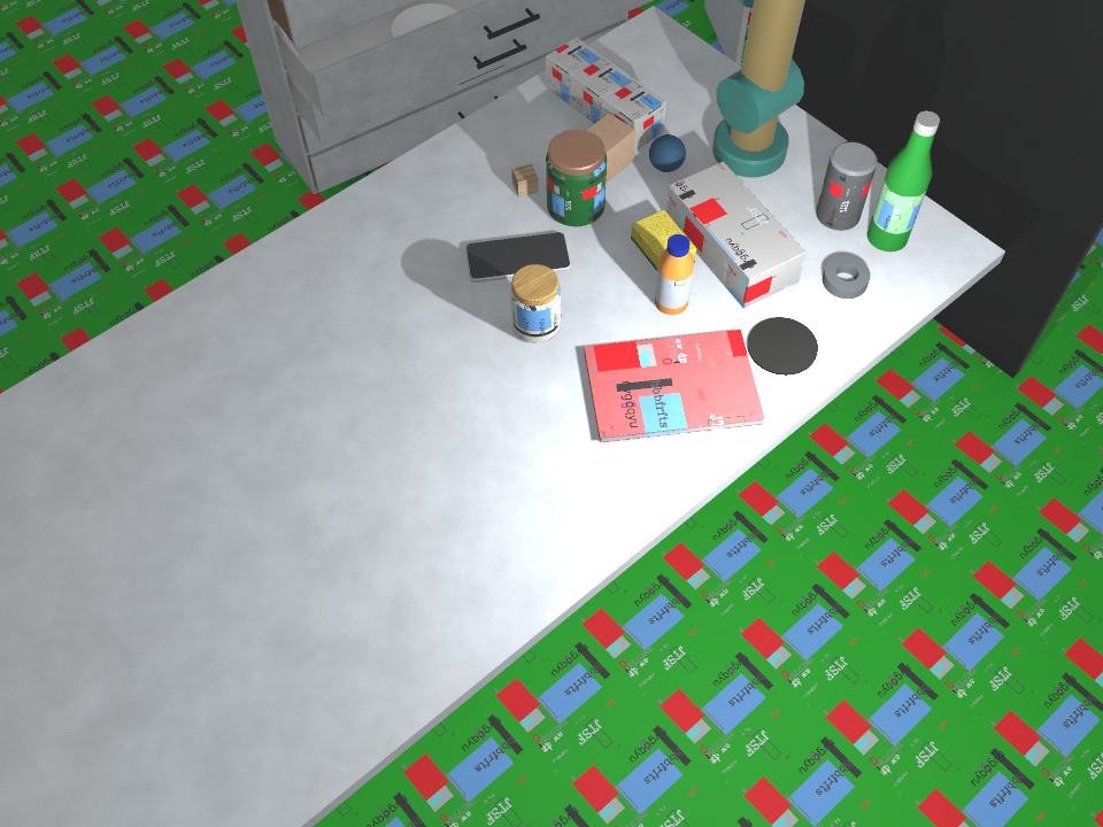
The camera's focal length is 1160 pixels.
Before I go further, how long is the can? Approx. 0.13 m
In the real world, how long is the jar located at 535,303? Approx. 0.11 m
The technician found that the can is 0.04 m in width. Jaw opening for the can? 0.04 m
